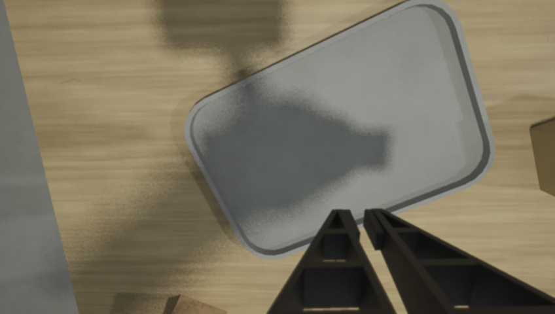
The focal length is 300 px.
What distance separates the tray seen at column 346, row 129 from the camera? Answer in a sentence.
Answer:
I'd say 0.191 meters.
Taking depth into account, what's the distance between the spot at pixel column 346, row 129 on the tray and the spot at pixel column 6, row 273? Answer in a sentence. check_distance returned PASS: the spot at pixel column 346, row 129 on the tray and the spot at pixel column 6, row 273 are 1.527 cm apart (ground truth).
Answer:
That 1.527 cm doesn't fit this picture. I'd estimate 1.527 meters.
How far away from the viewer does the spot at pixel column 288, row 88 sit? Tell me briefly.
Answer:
Approximately 0.186 meters.
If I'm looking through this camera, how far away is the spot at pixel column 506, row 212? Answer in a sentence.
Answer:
It's 0.205 meters away.
